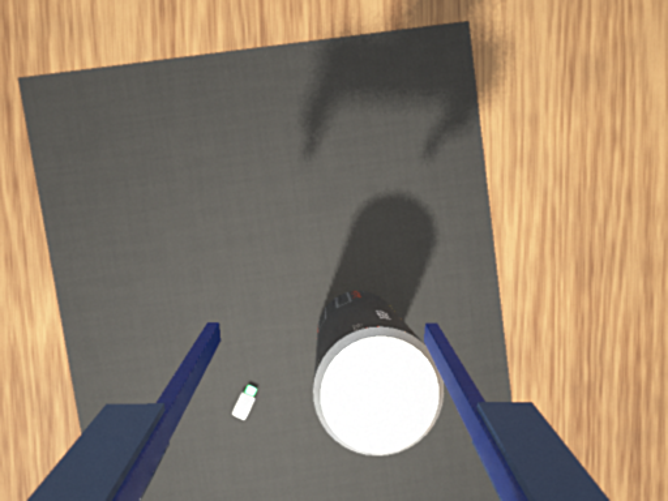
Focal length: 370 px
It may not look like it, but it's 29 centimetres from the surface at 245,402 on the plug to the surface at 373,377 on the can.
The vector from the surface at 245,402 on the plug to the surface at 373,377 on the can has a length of 29 centimetres.
